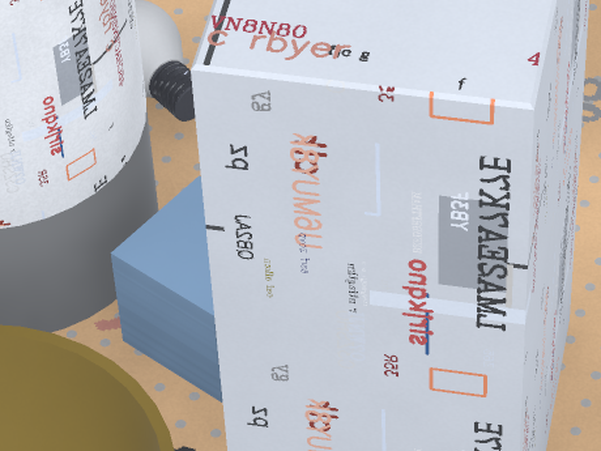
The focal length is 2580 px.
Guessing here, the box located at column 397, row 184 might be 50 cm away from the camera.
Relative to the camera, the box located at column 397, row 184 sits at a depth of 47.1 cm.
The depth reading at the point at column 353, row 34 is 46.4 cm.
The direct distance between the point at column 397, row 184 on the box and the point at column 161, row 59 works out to 21.3 cm.
